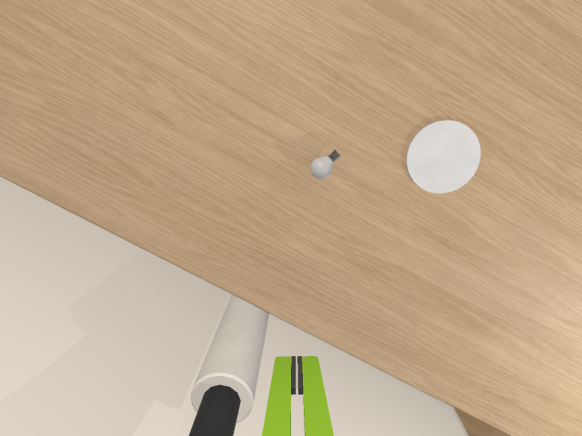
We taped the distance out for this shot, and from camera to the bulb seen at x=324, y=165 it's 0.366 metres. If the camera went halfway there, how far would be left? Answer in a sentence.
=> That would be 0.183 metres.
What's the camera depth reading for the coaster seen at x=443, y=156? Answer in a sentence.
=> That's 0.378 metres.
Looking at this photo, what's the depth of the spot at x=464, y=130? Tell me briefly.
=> 0.37 metres from the camera.
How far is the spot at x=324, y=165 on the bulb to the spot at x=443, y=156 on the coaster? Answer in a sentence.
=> I get 0.13 metres.
